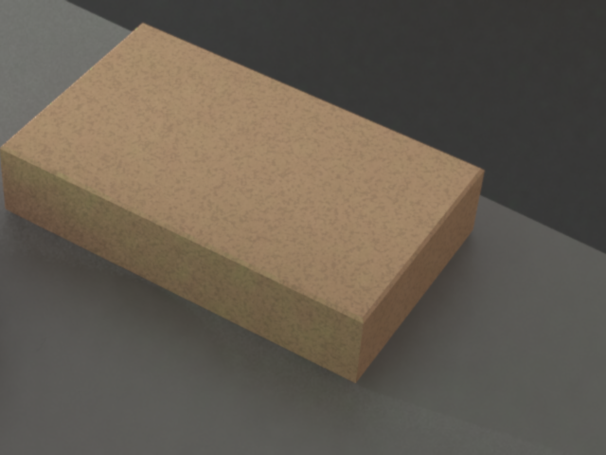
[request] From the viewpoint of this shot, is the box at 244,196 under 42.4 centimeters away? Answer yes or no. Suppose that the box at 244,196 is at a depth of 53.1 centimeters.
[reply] no
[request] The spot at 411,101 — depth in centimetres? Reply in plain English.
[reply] Along the camera's viewing axis, the spot at 411,101 is 260.5 centimeters out.
